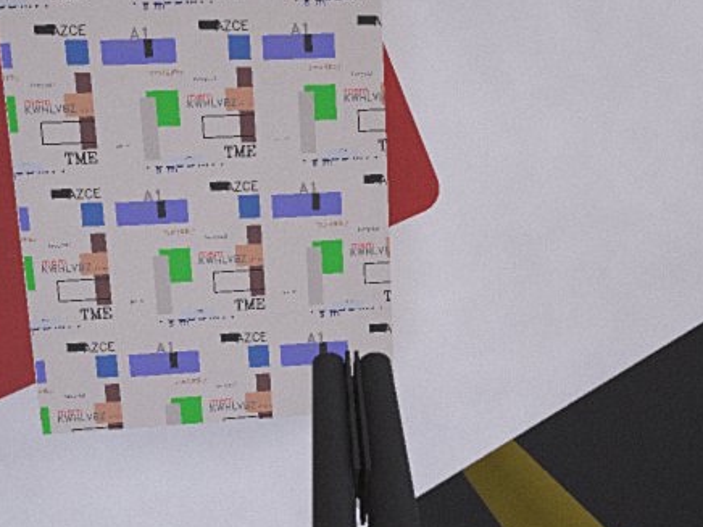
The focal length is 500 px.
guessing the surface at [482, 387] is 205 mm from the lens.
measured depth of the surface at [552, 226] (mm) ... 283
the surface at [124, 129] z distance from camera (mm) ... 213
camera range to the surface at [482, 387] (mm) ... 287
